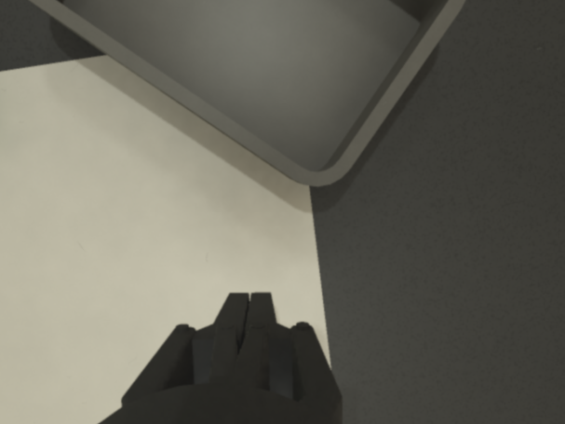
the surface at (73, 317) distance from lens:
21.9 cm
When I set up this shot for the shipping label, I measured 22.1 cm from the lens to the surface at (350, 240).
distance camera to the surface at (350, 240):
22.1 cm
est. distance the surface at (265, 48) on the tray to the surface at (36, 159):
15.1 cm
